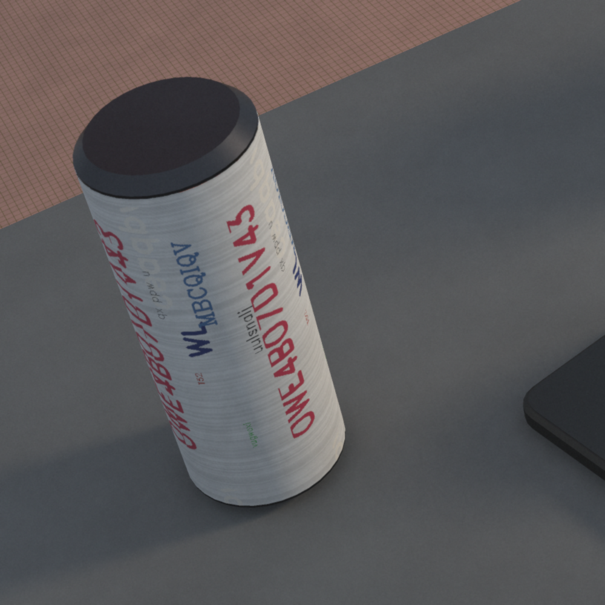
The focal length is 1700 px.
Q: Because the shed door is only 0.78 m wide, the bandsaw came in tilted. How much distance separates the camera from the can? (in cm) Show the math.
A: Physical size: about 5.2 cm
Opposite edges: (132, 323), (298, 261)
Apparent size = sqrt((298 - 132)^2 + (323 - 261)^2) = 177 px
Depth = focal length * physical size / apparent size = 1700 * 5.2 / 177 = 49.9 cm
